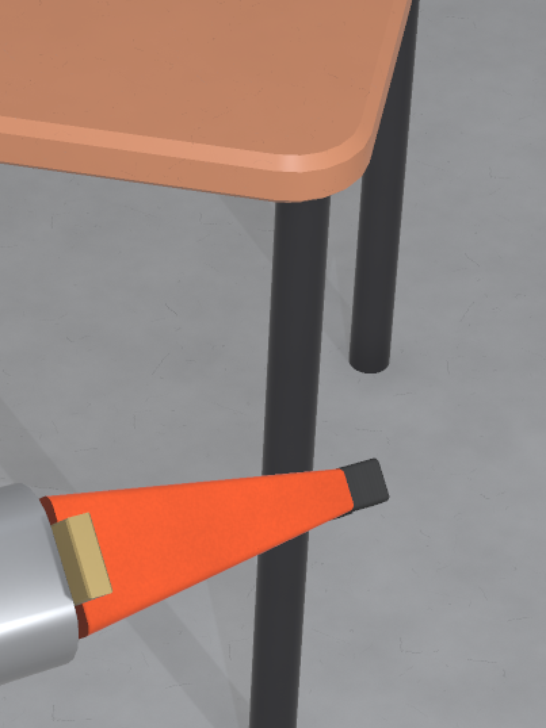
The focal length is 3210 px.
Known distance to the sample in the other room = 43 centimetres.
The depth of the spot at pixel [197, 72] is 165 centimetres.
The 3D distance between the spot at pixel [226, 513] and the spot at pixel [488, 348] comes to 148 centimetres.
